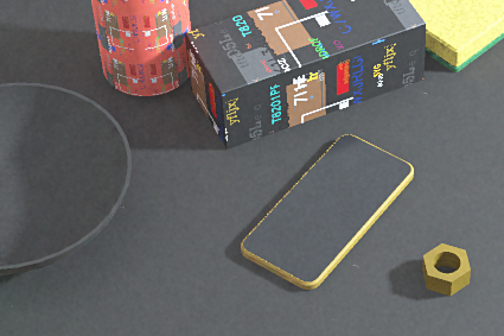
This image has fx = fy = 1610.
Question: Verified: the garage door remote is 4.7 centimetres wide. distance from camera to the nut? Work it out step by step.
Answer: Actual size: about 3.5 cm
Edge pixels: (422, 269), (470, 269)
Size in the image = 470 - 422 = 48 px
Distance = focal length * actual size / size in the image = 1610 * 3.5 / 48 = 117.4 cm
